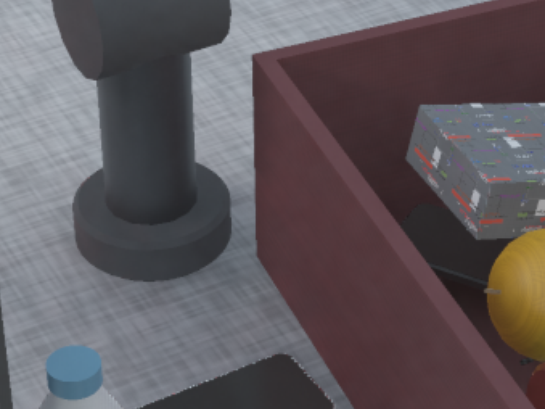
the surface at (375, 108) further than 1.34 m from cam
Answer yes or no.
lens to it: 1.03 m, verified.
no

